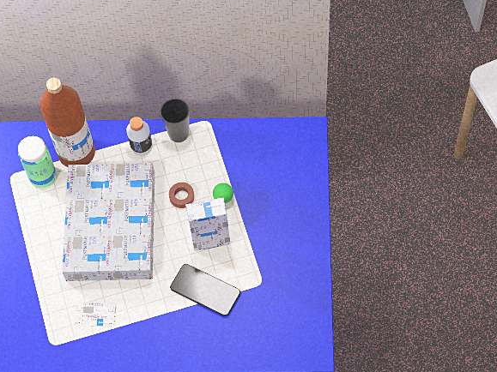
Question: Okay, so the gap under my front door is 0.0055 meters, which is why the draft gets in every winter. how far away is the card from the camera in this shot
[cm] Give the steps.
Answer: Real span ≈ 8.5 cm
Edges: (77, 313), (115, 315)
Span in pixels = sqrt((115 - 77)^2 + (315 - 313)^2) = 38 px
Focal length ≈ 1270 px
Depth = focal length * real span / span in pixels = 1270 * 8.5 / 38 = 284.1 cm
